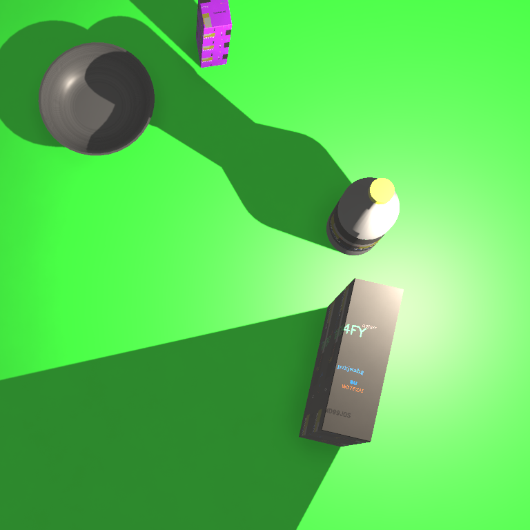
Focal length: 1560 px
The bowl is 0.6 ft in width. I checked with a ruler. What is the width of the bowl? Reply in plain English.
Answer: 0.6 ft wide.
